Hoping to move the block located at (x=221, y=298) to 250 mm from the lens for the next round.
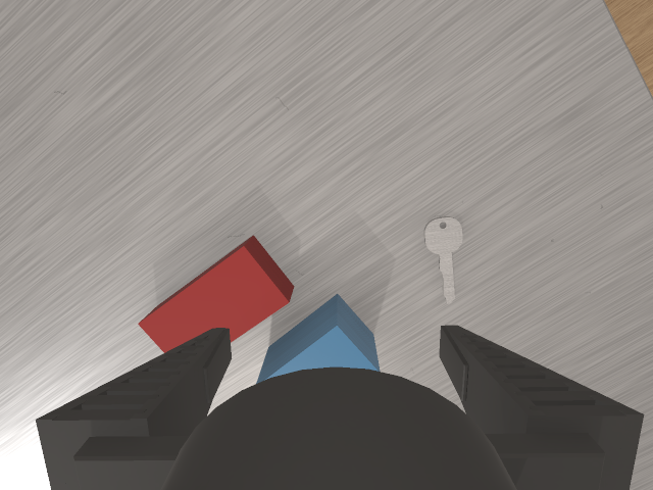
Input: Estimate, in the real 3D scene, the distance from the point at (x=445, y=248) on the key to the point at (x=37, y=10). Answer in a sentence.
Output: That's roughly 254 mm.
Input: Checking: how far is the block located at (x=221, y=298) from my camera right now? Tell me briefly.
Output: Depth: 224 mm.
